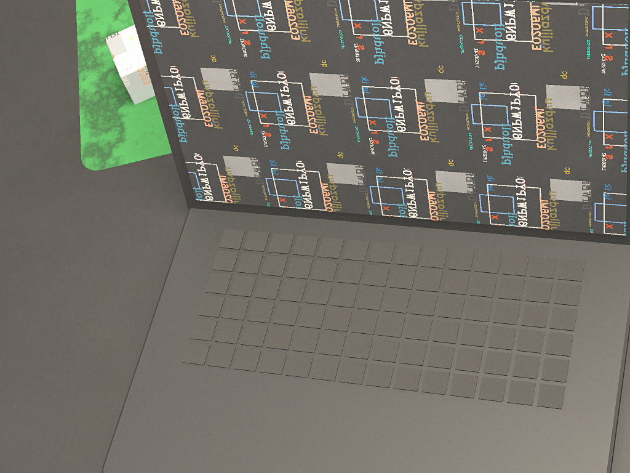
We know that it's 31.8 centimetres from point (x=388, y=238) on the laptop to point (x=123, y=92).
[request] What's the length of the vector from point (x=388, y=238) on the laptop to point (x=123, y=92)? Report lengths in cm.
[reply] It's 31.8 centimetres, as stated.
